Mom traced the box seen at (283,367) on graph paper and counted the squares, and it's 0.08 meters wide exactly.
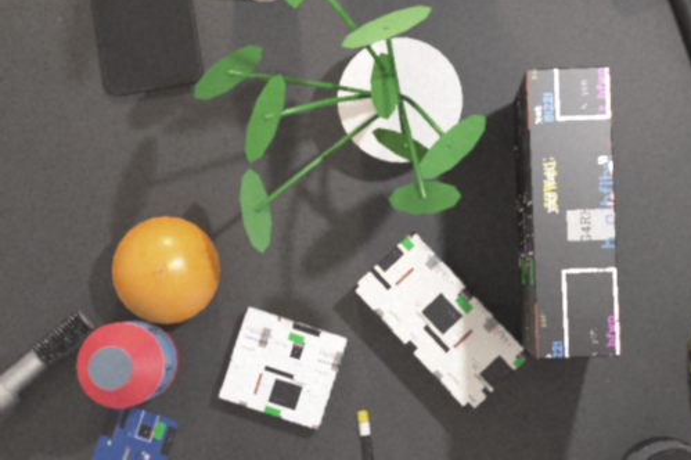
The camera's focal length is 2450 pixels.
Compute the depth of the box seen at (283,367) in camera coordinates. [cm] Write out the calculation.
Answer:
Physical size ≈ 8.0 cm (as stated)
Opposite edges: (234, 352), (332, 384)
Apparent size = √((332 - 234)² + (384 - 352)²) = 103 px
Distance = focal length × physical size / apparent size = 2450 × 8.0 / 103 = 190.3 cm
